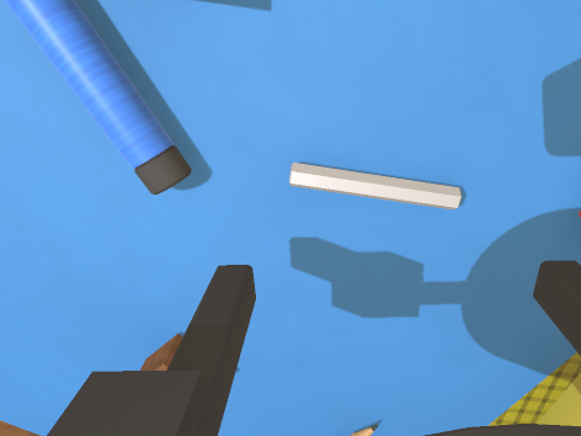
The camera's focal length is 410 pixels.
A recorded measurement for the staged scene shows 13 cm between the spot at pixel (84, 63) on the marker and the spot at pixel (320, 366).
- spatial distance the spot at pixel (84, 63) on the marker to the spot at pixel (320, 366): 13 cm
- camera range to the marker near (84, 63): 11 cm
